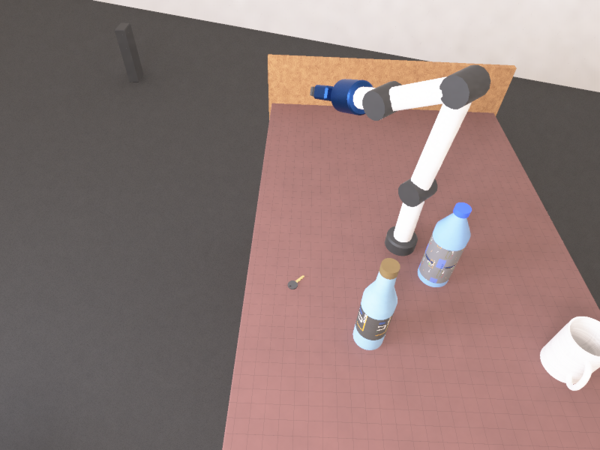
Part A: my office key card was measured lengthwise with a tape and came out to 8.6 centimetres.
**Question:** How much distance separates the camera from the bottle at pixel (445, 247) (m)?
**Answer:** 0.804 m

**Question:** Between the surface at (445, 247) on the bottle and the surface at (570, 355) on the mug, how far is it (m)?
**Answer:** 0.278 m

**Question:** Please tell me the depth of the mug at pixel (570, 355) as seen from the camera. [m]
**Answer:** 0.716 m

